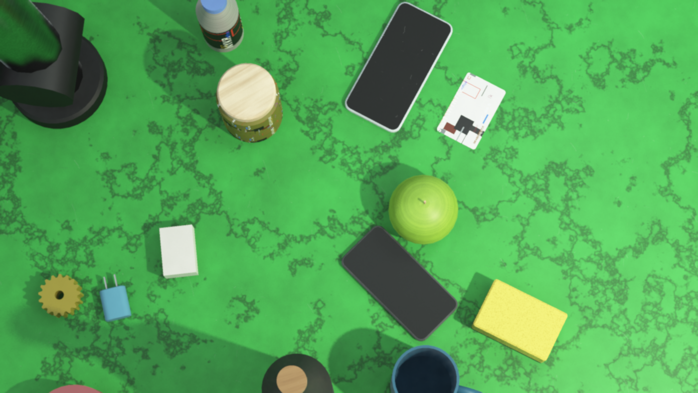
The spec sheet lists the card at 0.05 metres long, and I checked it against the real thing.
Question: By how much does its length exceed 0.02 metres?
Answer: It works out to 0.03 metres.

